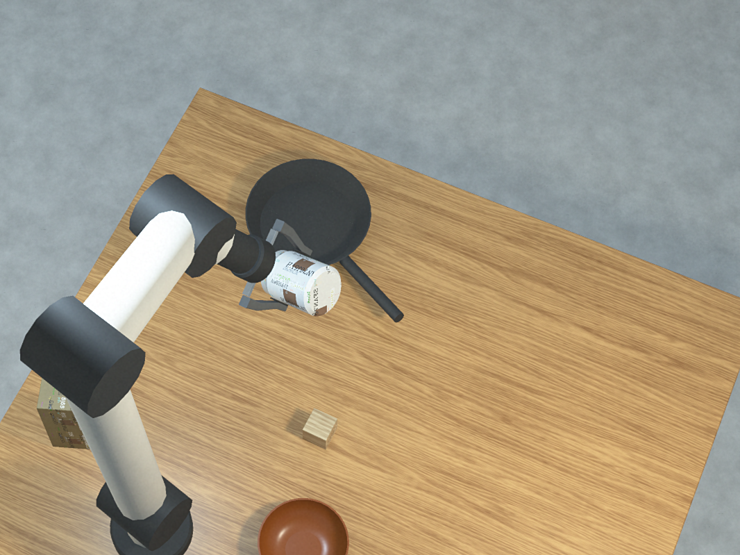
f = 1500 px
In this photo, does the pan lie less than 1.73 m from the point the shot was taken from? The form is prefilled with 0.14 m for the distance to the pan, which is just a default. No.
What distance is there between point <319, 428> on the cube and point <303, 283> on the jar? 0.37 m.
